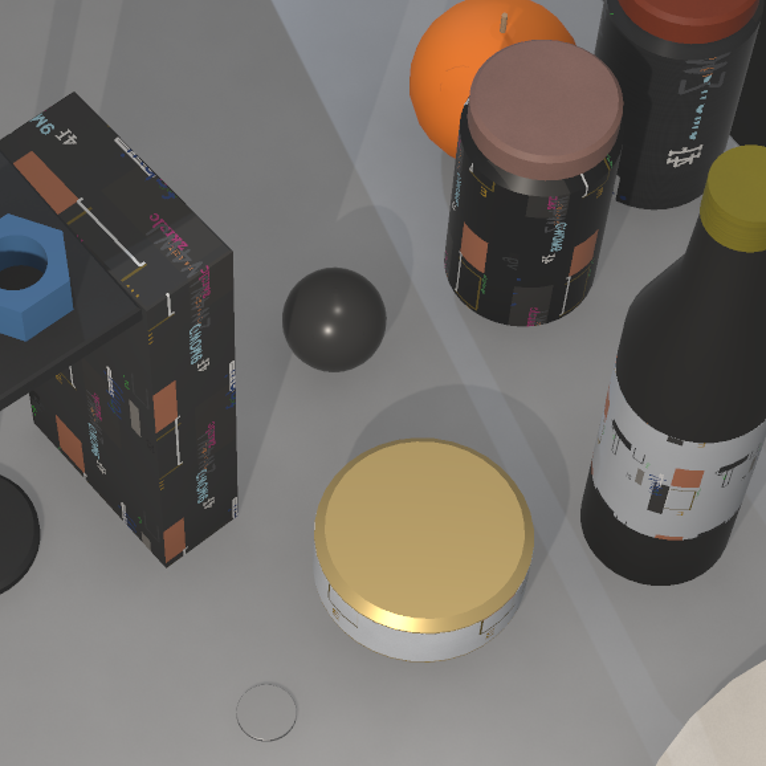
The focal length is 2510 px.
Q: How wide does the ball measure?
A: approximately 0.042 meters
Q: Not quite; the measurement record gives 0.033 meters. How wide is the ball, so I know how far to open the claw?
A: 0.033 meters
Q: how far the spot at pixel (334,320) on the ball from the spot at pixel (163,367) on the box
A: approximately 0.122 meters
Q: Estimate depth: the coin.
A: approximately 0.766 meters
